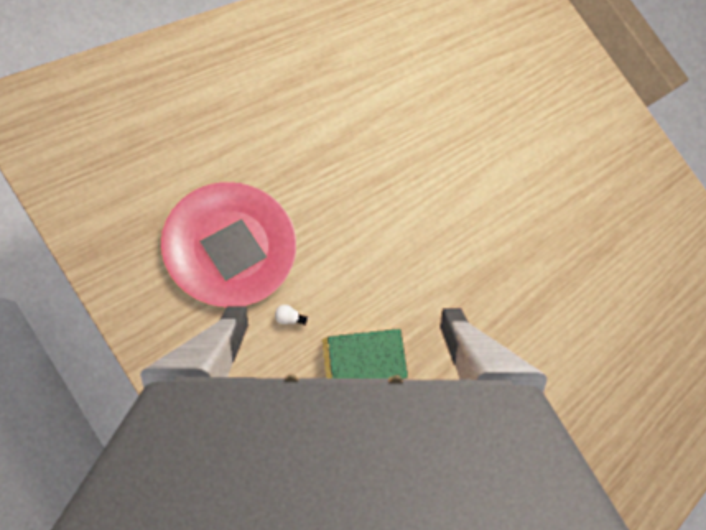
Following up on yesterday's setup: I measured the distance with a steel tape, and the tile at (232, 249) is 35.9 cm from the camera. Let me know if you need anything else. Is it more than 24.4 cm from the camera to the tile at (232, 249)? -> yes
